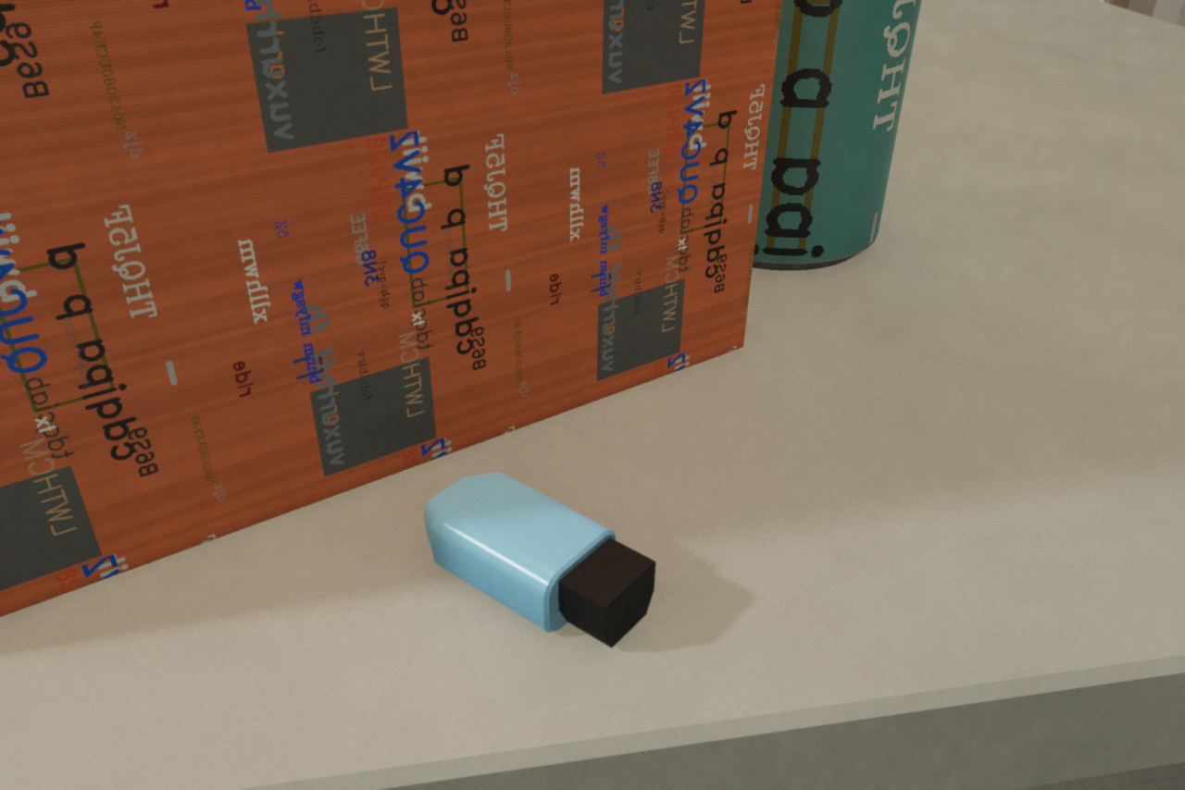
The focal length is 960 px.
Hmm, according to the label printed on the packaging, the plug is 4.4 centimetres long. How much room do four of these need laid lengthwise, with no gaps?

17.6 centimetres.

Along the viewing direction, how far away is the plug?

~16.1 centimetres.

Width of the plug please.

~2.1 centimetres.

